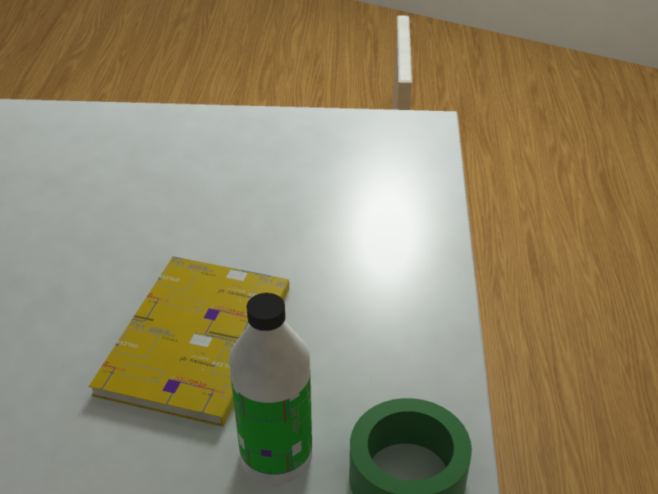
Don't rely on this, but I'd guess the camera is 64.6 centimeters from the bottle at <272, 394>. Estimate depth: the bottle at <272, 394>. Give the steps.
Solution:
Physical span ~ 6.4 cm
Endpoints: (233, 390), (310, 386)
Span in pixels = sqrt((310 - 233)**2 + (390 - 386)**2) = 77 px
Focal length ~ 880 px
Depth = focal length * physical span / span in pixels = 880 * 6.4 / 77 = 73.1 cm
